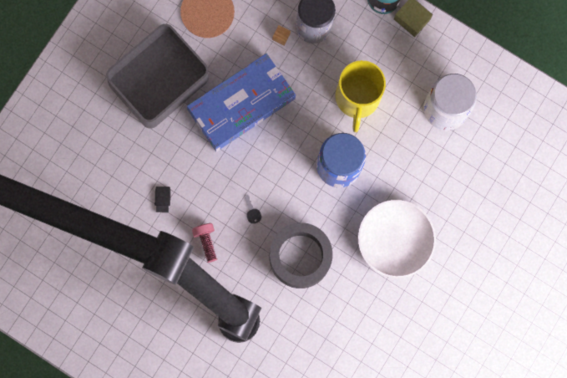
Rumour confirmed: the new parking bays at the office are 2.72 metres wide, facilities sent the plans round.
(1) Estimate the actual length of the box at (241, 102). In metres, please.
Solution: approx. 0.17 metres
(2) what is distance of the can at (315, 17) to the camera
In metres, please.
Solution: approx. 2.96 metres
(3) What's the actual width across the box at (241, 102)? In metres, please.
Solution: approx. 0.1 metres
